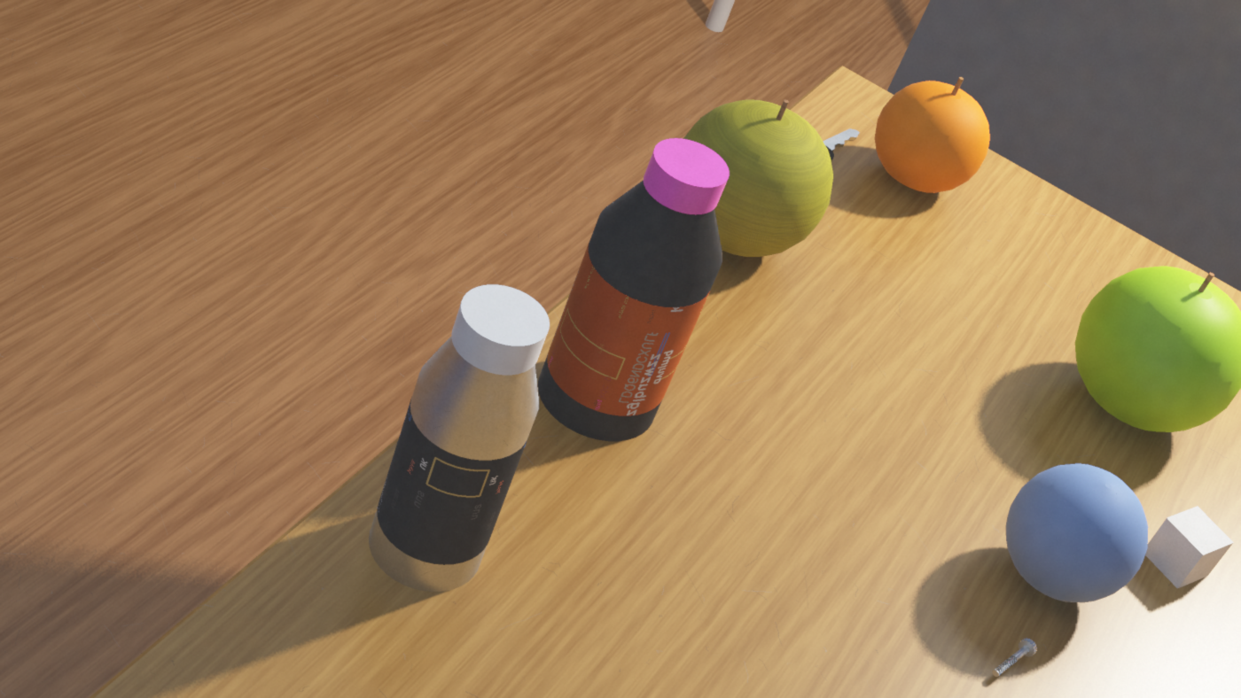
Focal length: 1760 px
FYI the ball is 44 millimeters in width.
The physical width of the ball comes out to 44 millimeters.
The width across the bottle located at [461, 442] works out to 33 millimeters.
